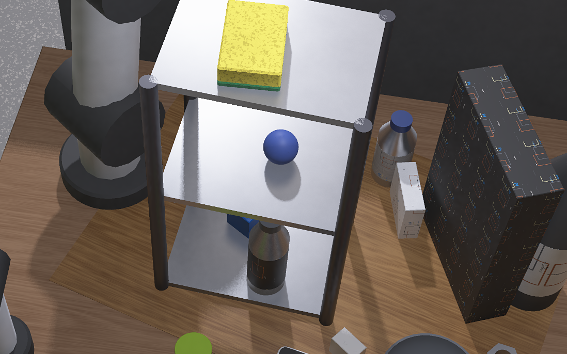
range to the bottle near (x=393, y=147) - 145.9 centimeters
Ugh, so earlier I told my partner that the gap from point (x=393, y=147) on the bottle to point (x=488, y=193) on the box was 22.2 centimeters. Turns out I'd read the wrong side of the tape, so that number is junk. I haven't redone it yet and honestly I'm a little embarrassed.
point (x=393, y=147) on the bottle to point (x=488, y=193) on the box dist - 23.7 centimeters
